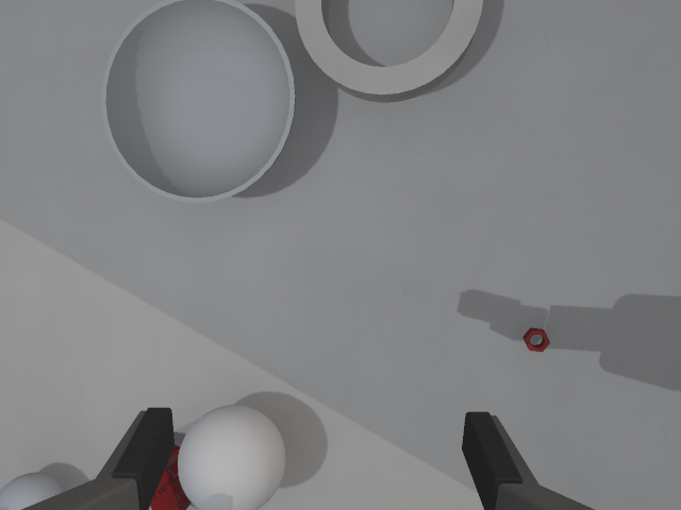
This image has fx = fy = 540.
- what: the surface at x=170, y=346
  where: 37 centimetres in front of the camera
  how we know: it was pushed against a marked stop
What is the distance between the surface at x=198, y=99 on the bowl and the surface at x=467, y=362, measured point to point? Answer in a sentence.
It comes to 24.3 centimetres.
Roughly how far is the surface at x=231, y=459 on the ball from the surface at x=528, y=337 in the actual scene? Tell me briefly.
Straight line: 18.9 centimetres.
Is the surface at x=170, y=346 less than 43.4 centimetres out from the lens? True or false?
True.
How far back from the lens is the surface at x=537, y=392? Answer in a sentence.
It's 33.6 centimetres away.
